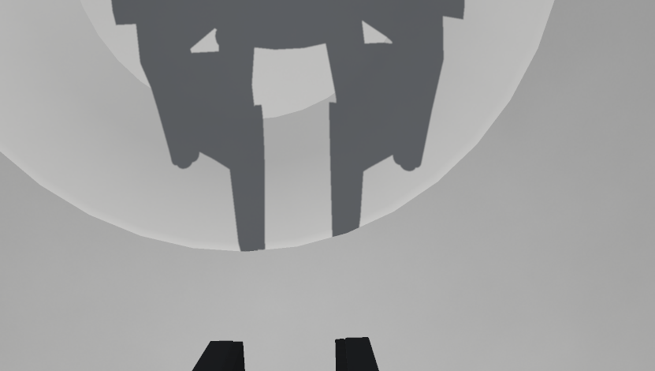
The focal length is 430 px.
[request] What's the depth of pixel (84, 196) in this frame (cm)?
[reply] 14 cm
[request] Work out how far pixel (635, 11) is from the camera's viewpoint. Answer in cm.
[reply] 15.7 cm
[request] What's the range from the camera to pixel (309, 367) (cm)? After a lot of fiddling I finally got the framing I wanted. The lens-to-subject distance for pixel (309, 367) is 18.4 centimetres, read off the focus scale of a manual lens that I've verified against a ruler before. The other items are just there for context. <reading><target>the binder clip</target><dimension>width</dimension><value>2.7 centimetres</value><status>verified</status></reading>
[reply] 18.4 cm
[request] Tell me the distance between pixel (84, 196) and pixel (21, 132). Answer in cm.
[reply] 2.8 cm
